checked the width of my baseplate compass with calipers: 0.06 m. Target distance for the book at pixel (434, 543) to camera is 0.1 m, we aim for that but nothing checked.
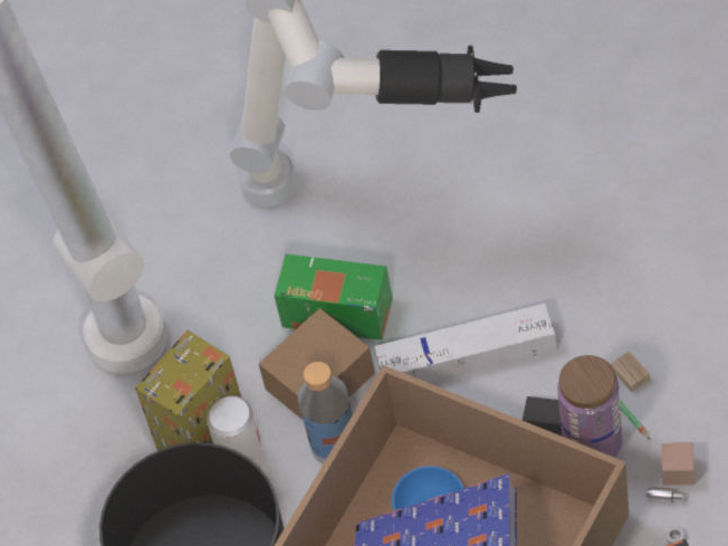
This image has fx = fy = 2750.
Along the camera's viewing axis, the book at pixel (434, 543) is 2.94 m out.
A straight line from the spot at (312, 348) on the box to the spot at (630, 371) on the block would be 0.37 m long.
